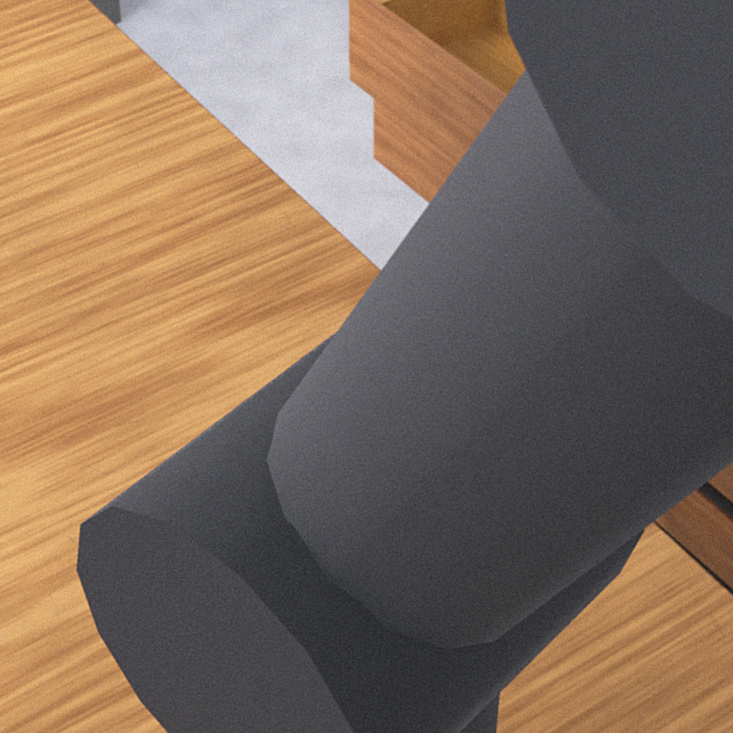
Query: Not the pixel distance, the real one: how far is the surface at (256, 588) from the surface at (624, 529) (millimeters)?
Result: 80 mm.
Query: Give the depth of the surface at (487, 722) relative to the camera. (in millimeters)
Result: 441 mm.
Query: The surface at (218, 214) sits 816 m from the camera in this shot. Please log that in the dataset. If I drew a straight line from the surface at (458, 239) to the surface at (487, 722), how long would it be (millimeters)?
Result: 192 mm.
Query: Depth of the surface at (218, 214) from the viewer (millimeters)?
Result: 816 m can't be right. It looks like about 816 mm.
